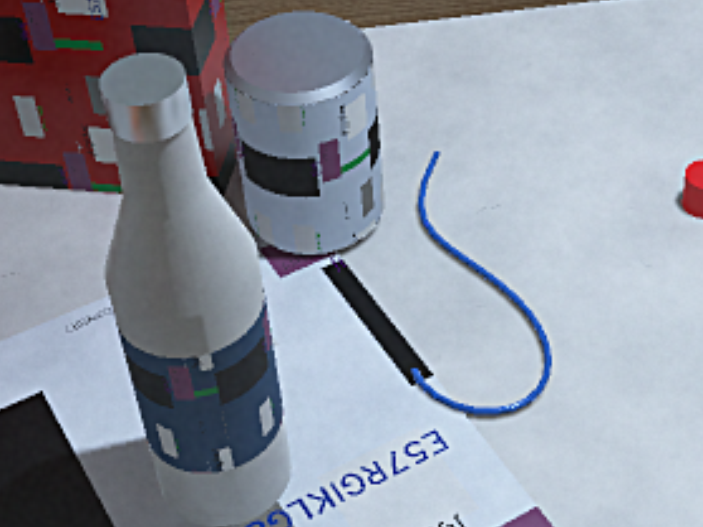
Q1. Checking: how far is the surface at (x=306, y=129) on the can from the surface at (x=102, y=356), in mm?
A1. About 152 mm.

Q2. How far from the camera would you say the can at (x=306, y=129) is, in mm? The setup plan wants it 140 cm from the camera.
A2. About 724 mm.

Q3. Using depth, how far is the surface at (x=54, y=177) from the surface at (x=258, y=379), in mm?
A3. About 265 mm.

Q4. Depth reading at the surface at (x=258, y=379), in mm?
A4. About 624 mm.

